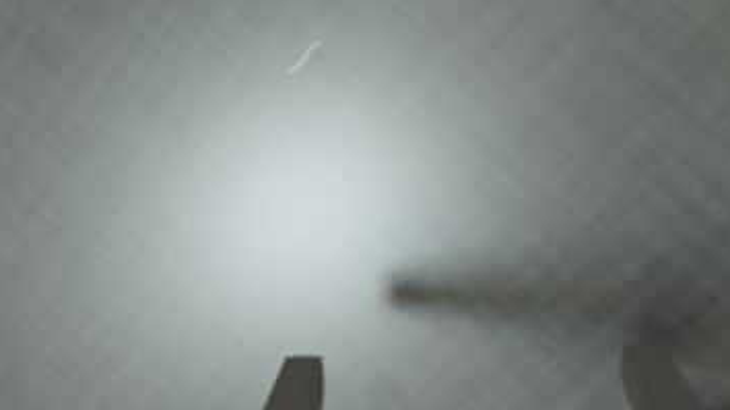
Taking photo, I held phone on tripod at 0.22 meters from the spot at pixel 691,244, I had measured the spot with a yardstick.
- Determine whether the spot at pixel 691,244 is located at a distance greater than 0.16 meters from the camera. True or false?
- True.
